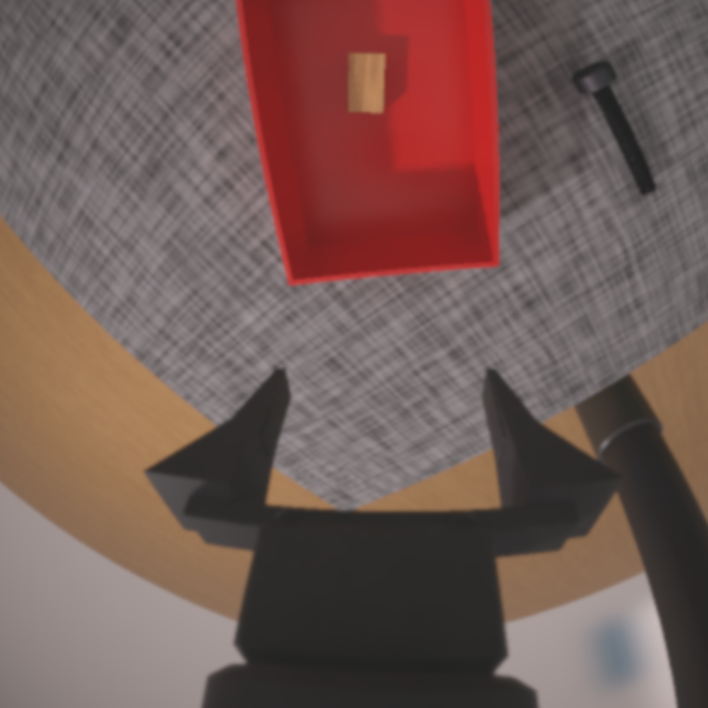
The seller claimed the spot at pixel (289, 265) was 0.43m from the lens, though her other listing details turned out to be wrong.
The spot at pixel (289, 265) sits 0.24m from the camera.
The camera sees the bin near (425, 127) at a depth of 0.23m.
